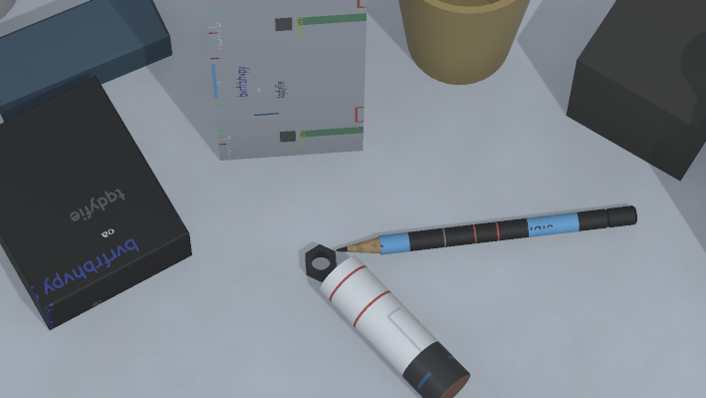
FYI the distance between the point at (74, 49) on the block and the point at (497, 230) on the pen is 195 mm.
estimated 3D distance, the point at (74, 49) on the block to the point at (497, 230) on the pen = 195 mm
